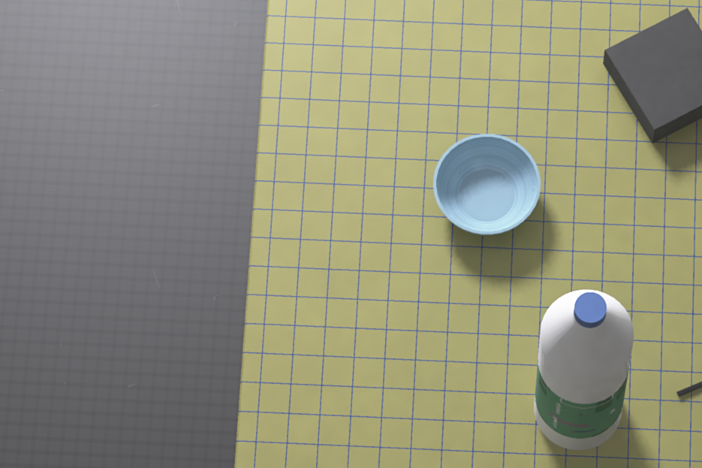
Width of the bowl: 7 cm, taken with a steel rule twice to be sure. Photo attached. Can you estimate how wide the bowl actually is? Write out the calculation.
Physical size = 7.0 cm (as stated)
Answer: 7.0 cm
